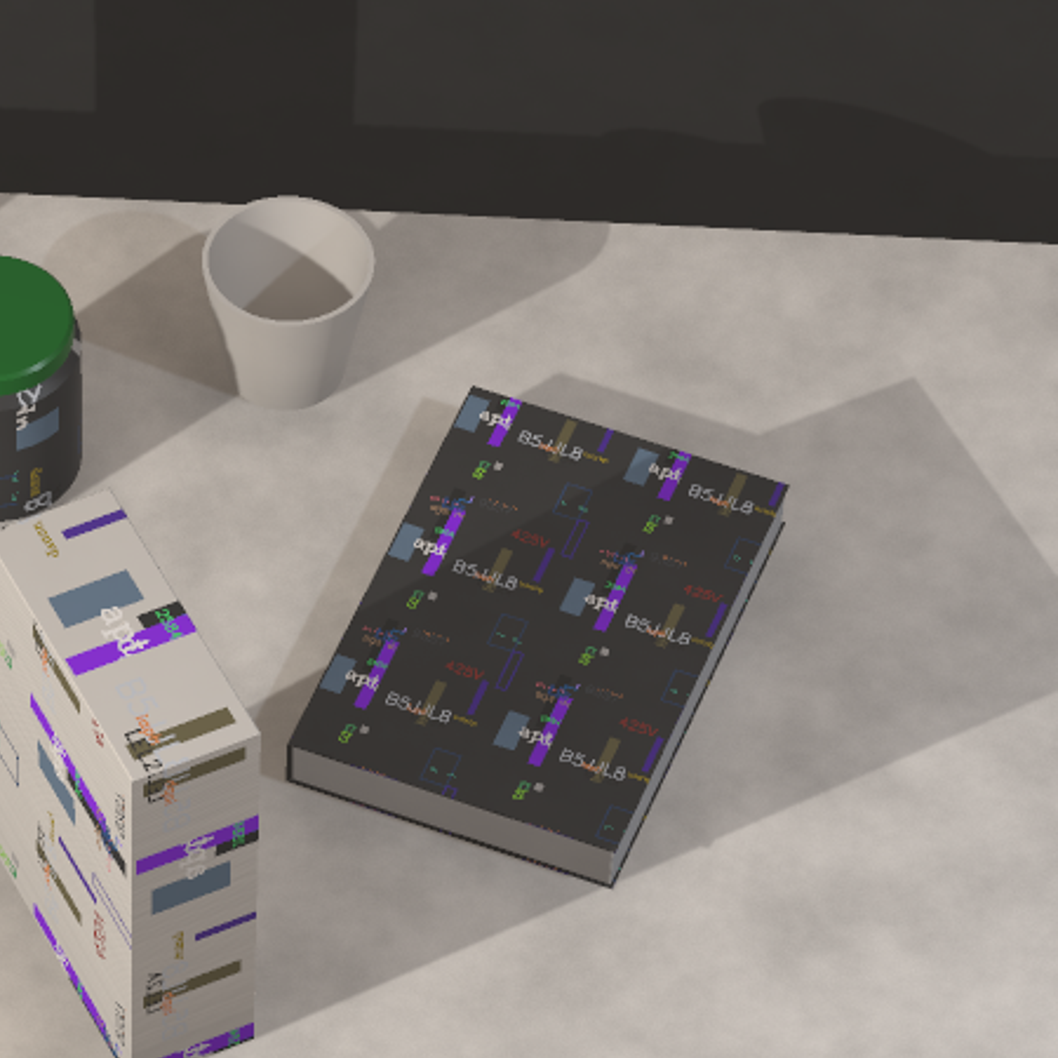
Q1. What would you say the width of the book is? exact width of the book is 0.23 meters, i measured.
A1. 0.23 meters

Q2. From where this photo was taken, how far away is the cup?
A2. about 4.83 meters

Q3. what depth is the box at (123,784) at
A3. about 4.24 meters

